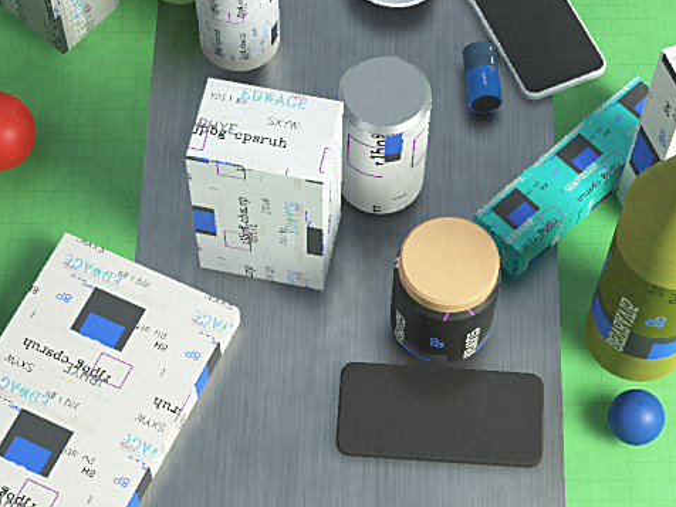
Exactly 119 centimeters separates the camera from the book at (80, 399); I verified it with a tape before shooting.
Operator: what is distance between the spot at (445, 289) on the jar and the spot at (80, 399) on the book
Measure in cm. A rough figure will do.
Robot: 27
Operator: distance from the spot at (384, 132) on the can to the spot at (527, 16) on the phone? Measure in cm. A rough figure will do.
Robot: 24
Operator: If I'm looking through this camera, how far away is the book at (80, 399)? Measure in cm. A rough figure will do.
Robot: 119
